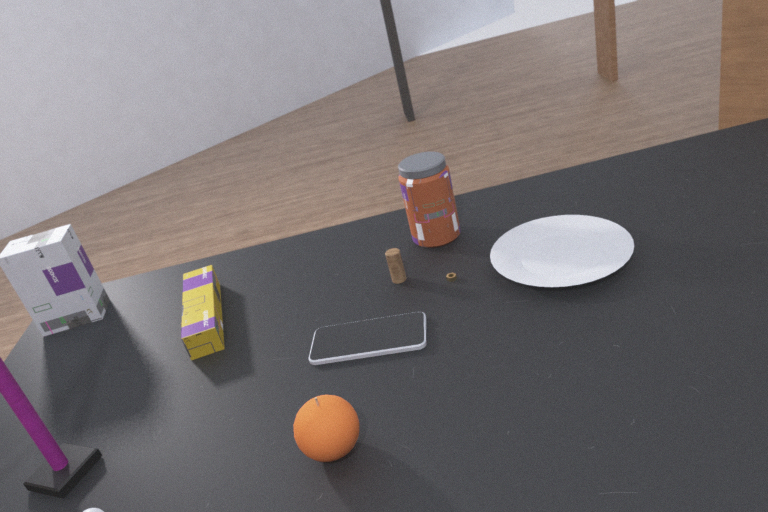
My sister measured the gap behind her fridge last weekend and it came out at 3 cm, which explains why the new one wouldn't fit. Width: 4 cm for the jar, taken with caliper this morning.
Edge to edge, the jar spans 4 cm.
